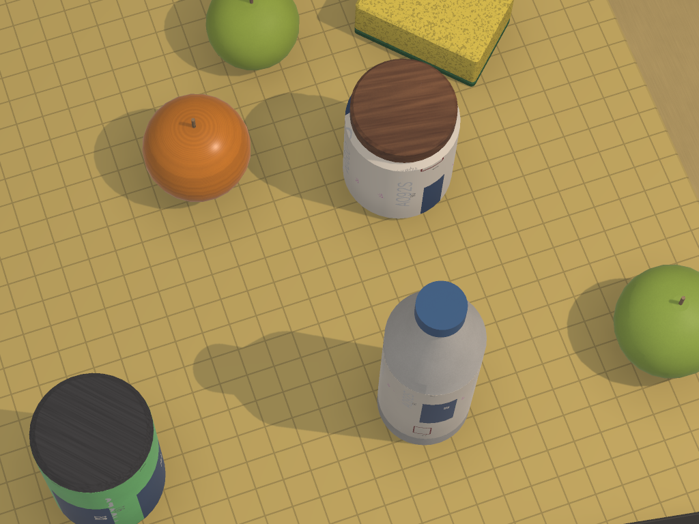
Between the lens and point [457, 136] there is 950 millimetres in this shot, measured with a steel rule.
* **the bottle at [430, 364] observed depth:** 857 millimetres
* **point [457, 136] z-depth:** 950 millimetres
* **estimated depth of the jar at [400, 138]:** 932 millimetres
